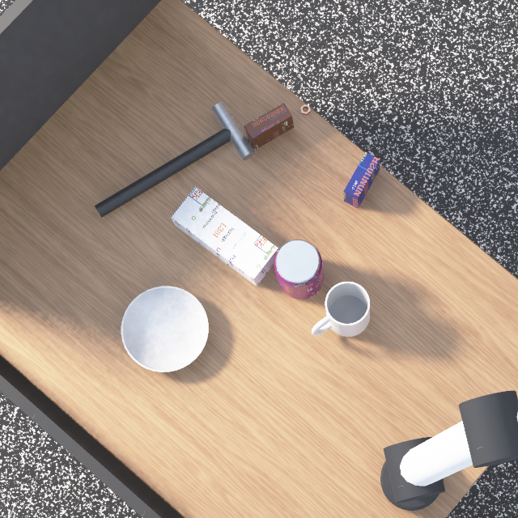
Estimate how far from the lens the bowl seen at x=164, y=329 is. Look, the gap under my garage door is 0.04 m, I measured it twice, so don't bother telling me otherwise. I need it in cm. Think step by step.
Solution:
Physical size ~ 14.9 cm
Endpoints: (121, 329), (208, 329)
Size in pixels = 208 - 121 = 87 px
Focal length ~ 1600 px
Distance = focal length * physical size / size in pixels = 1600 * 14.9 / 87 = 274.0 cm
